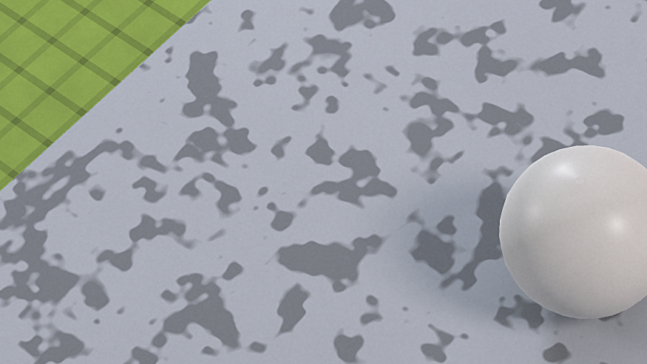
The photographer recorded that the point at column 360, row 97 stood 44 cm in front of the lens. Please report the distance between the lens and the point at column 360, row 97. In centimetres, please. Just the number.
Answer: 44
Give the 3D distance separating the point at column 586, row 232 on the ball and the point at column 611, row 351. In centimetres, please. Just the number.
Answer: 2.8
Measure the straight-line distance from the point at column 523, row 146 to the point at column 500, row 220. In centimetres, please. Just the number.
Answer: 3.6
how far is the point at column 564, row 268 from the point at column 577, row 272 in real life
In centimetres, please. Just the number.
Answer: 0.2
